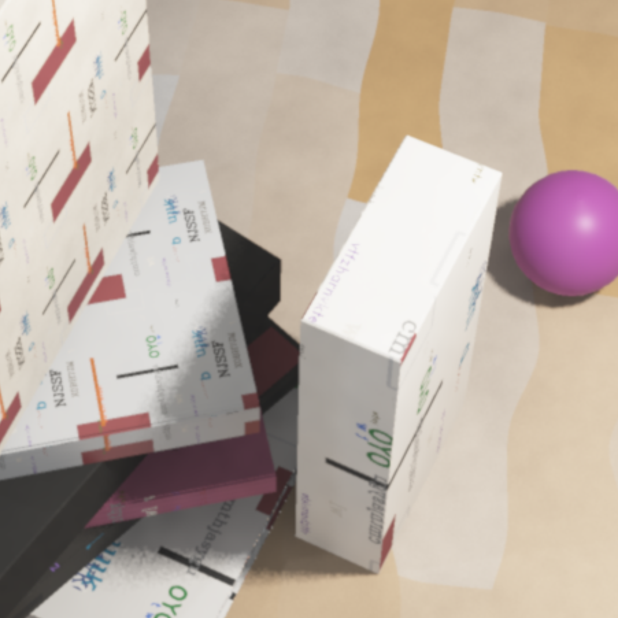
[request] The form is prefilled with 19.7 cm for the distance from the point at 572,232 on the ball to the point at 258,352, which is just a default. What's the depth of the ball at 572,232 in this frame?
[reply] The depth is 88.7 cm.
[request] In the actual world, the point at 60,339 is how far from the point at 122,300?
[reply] approx 3.2 cm
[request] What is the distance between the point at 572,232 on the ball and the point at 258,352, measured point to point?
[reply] About 14.7 cm apart.
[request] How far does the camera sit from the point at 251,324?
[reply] Depth: 85.5 cm.
